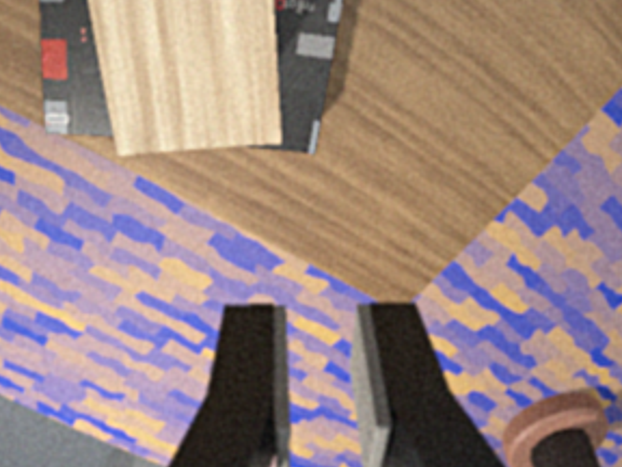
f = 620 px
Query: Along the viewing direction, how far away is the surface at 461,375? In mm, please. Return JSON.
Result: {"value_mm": 424}
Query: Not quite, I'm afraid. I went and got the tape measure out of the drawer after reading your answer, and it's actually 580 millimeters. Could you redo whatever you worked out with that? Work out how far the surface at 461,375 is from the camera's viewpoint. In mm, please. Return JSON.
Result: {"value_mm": 580}
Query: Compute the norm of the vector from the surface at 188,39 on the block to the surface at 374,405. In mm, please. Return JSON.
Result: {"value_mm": 168}
